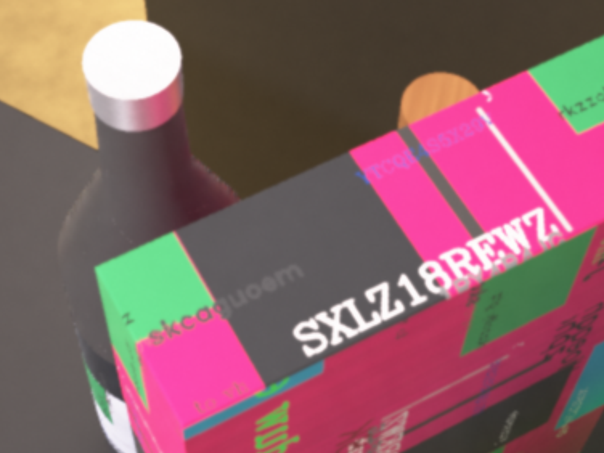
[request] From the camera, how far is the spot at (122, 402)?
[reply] 22 inches.
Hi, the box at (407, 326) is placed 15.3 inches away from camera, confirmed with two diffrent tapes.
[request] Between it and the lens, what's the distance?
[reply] 15.3 inches.
